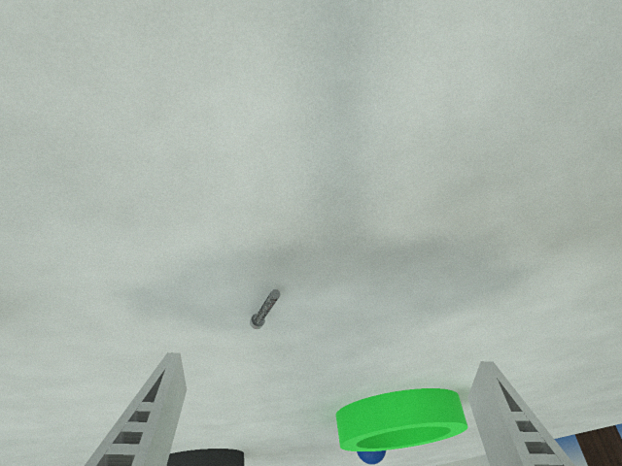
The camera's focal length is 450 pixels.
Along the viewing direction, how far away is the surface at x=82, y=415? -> 29.1 cm.
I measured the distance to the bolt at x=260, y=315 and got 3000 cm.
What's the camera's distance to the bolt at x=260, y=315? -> About 18.7 cm, going by the photo. Is 3000 cm a typo?
